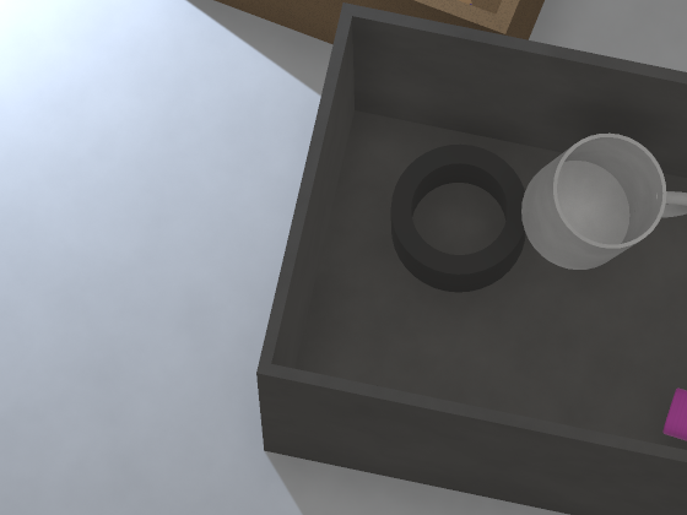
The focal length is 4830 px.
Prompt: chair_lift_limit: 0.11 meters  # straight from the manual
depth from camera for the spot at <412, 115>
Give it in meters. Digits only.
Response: 3.86

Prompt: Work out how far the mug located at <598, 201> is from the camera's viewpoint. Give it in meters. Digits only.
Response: 3.8

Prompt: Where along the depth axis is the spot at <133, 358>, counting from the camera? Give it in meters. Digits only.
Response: 3.82

